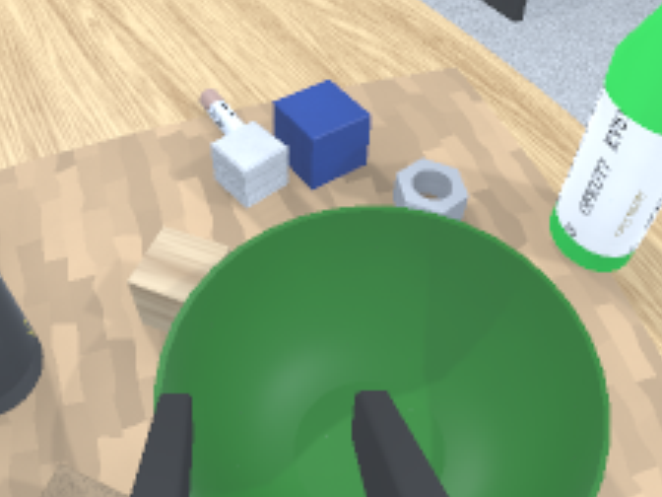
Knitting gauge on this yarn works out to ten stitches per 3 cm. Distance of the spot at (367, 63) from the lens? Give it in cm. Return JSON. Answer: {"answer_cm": 48}
